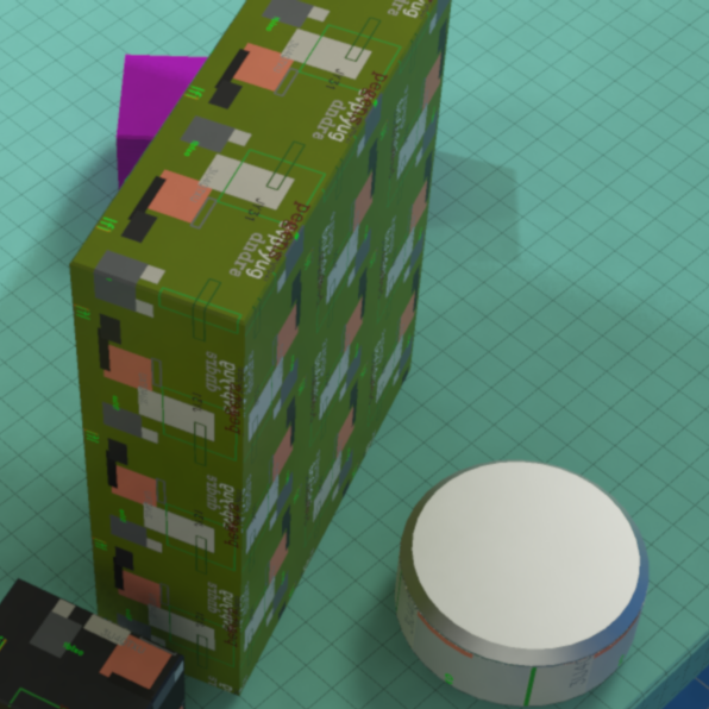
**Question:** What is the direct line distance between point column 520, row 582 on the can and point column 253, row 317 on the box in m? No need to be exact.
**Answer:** 0.19 m.

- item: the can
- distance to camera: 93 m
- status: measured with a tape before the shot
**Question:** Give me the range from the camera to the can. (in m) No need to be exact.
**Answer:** About 0.73 m, going by the photo. Is 93 m a typo?

